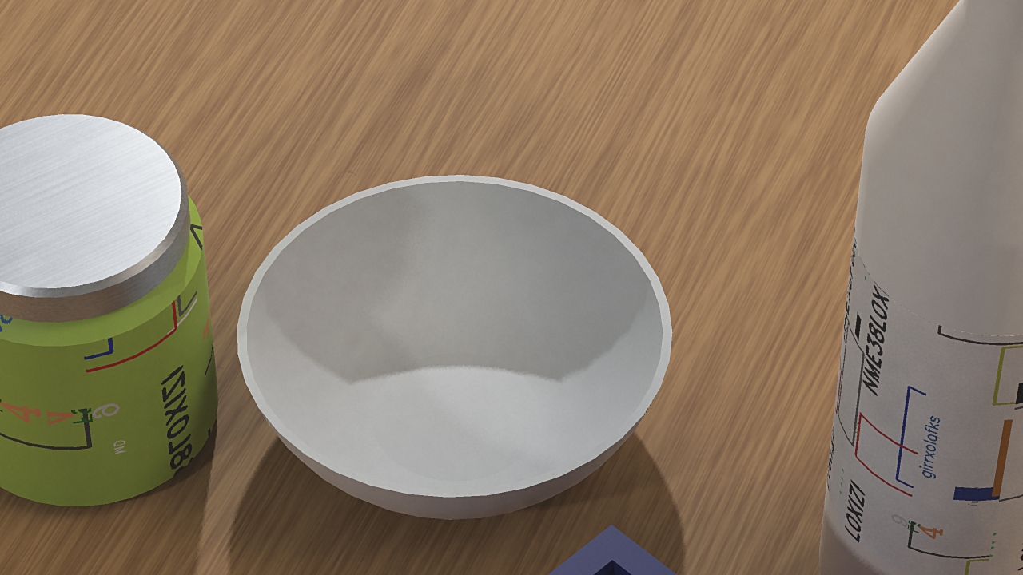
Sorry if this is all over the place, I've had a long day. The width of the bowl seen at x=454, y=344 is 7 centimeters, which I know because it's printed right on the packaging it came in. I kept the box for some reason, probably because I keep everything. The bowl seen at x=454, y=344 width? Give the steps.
True size ~ 7.0 cm (your figure)
There's nothing to calculate: the width is 7.0 cm.
